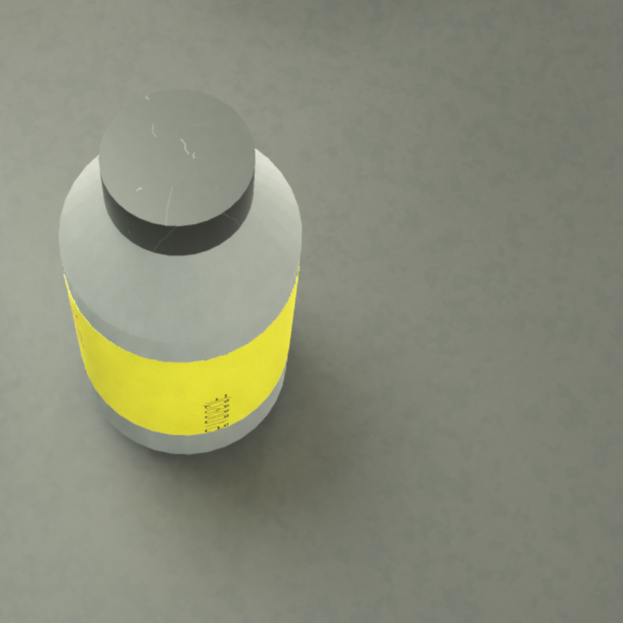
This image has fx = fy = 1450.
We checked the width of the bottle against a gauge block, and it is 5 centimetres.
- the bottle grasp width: 5 centimetres
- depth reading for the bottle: 29 centimetres
